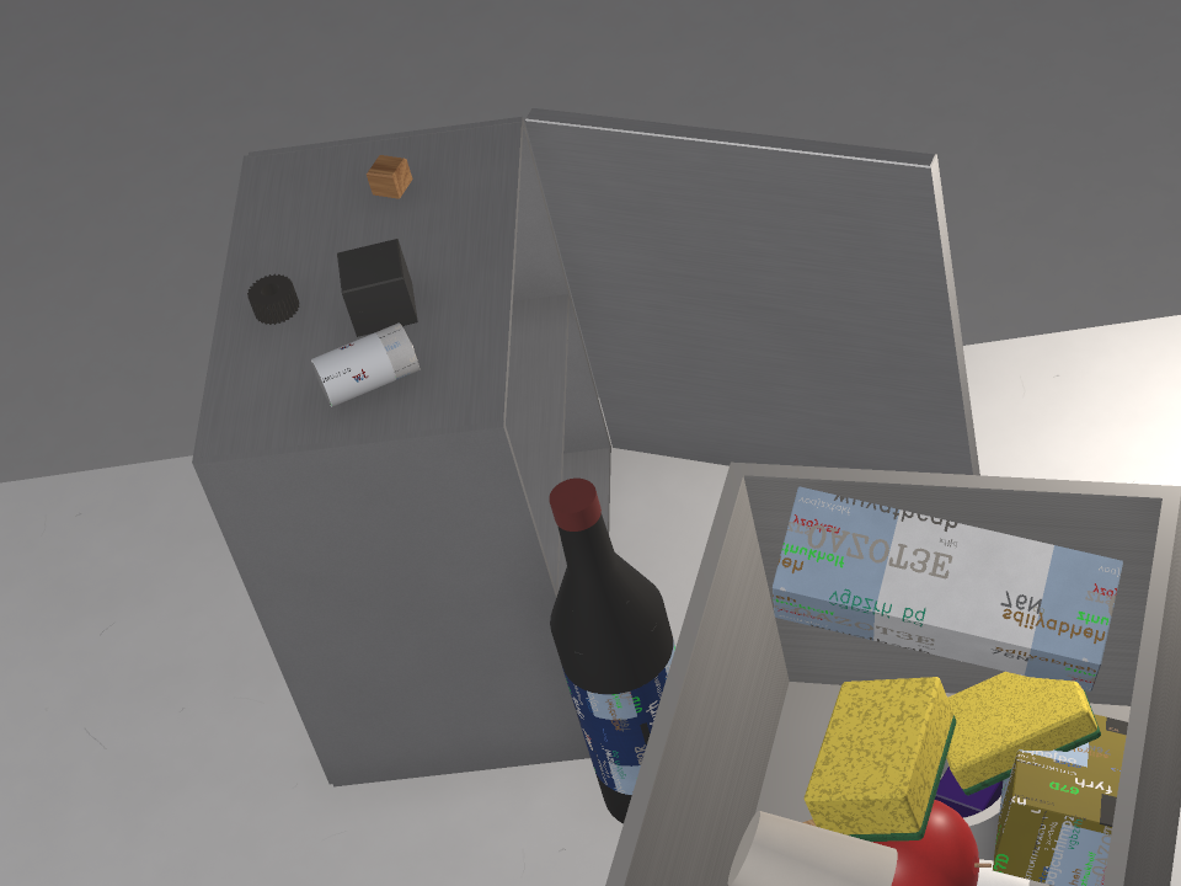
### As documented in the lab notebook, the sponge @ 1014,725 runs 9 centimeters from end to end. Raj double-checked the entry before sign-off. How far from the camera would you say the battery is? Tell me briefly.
167 centimeters.

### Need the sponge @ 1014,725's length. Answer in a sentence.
It's 9 centimeters long.

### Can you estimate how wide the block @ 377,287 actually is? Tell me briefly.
4 centimeters

